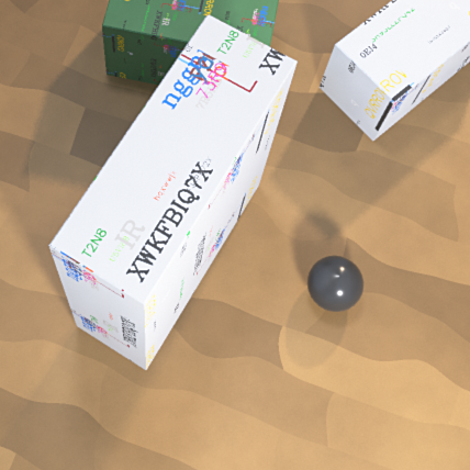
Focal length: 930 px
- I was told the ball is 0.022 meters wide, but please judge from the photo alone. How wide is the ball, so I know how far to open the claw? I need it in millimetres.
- About 38 mm.
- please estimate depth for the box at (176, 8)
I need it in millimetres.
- Estimated at 687 mm.
